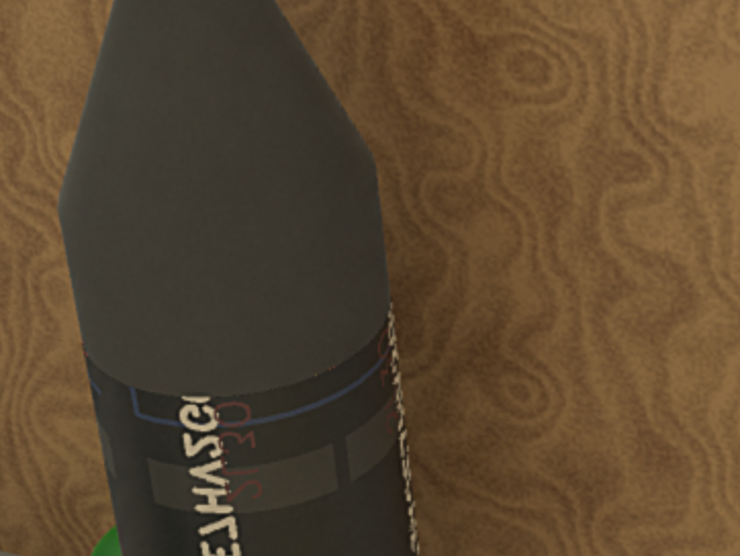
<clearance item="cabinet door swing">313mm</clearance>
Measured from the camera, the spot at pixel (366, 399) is 546mm away.
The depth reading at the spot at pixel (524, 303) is 601mm.
